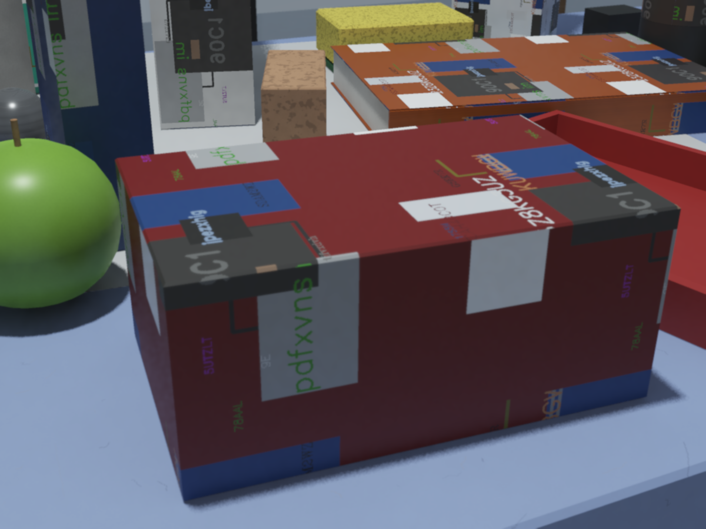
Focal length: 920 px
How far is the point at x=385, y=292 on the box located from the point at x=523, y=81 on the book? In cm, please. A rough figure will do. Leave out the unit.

35

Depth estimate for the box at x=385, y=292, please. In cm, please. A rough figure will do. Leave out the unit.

26

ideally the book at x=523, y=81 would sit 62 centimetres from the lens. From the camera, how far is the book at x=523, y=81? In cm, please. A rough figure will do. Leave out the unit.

57

